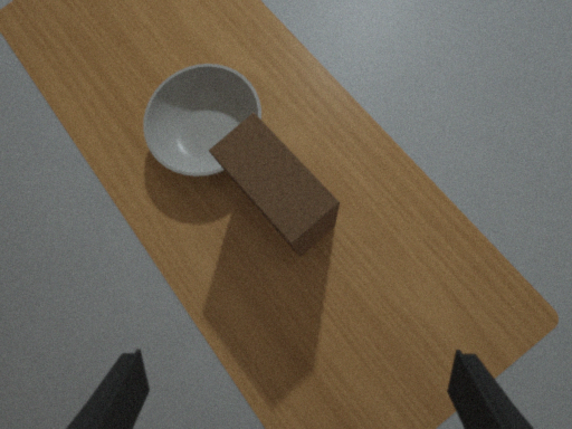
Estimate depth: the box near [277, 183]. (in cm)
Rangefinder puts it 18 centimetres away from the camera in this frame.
18 cm
